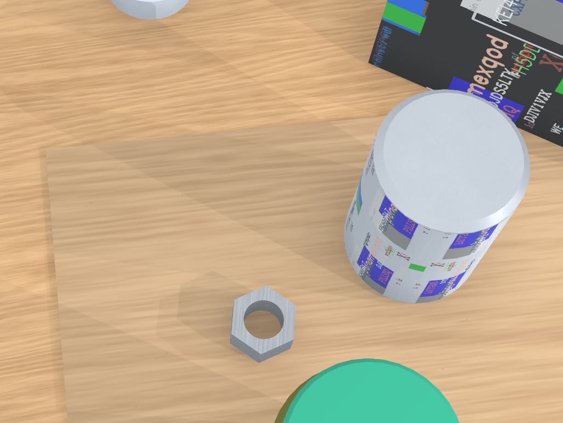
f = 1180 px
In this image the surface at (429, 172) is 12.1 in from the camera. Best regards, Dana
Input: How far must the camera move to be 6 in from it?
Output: 6.1 in
